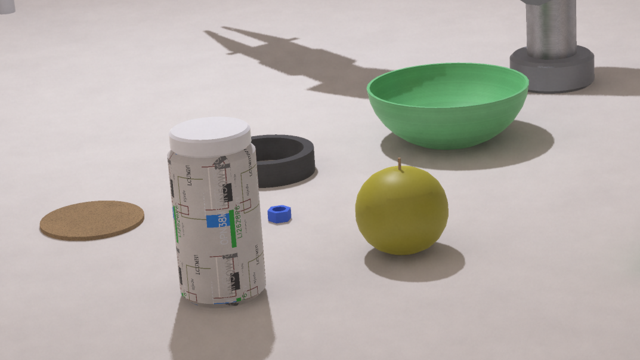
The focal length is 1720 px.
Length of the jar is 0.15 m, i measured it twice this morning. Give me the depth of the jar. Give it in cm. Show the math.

Actual size = 15.0 cm (your figure)
Edges: (208, 117), (225, 307)
Size in pixels = √((225 - 208)² + (307 - 117)²) = 191 px
Depth = focal length · actual size / size in pixels = 1720 · 15.0 / 191 = 135.1 cm
